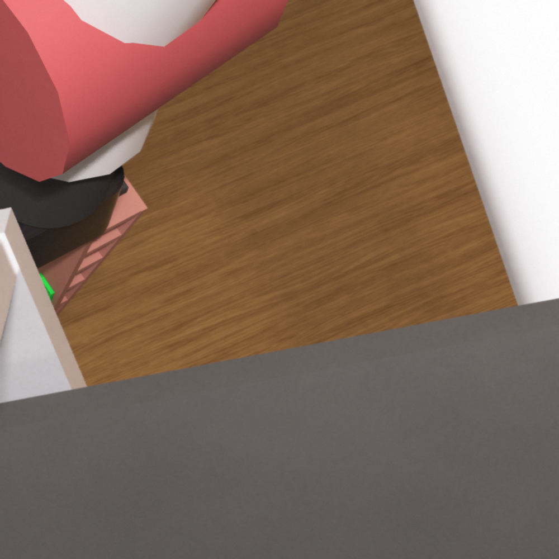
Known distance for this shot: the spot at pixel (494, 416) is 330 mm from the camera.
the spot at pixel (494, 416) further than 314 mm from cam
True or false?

True.

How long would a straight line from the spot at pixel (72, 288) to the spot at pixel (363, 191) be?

Approximately 1779 mm.

